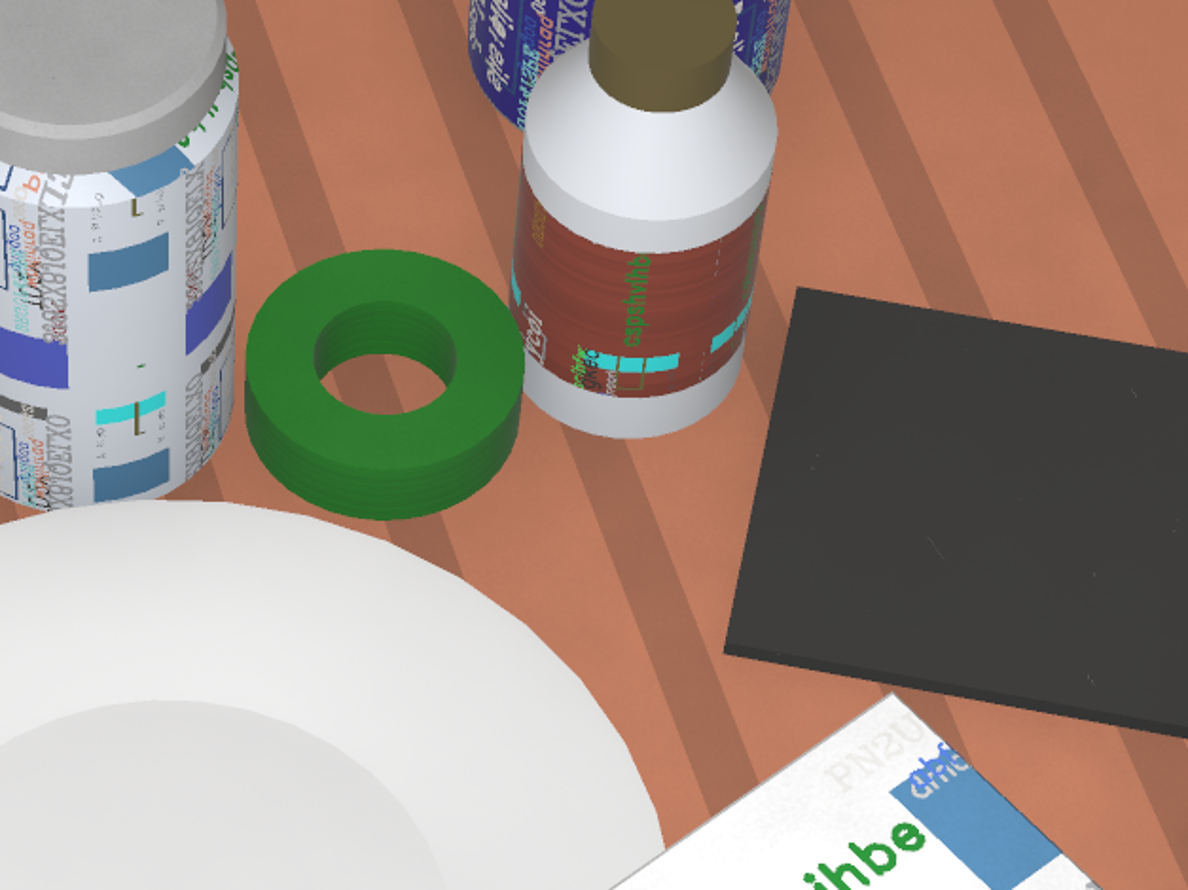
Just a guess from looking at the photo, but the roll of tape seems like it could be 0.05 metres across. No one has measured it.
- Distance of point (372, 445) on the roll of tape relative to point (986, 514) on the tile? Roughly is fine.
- 0.14 metres.
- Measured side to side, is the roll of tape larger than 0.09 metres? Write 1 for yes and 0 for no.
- 0
